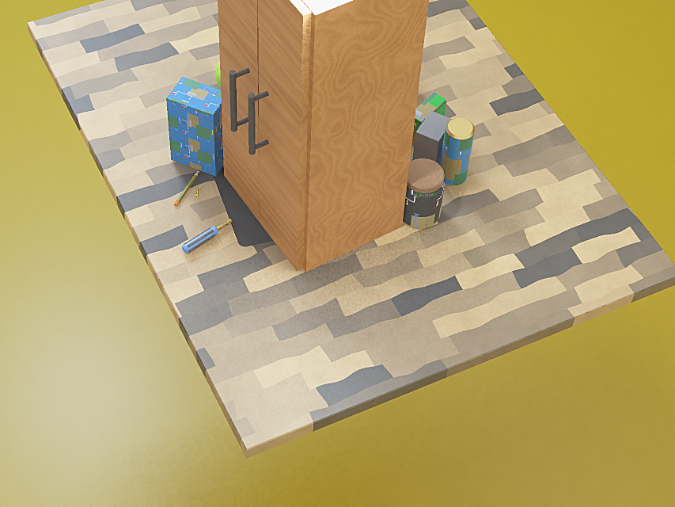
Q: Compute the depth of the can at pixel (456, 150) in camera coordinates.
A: It's roughly 2.54 m from the lens.
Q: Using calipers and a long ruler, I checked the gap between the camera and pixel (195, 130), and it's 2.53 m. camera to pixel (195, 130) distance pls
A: Using the given value, 2.53 m.
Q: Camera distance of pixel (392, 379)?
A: 2.35 m from the camera.
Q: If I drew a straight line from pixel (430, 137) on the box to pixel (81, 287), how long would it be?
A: 1.29 m
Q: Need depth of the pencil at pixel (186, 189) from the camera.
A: Depth: 2.58 m.
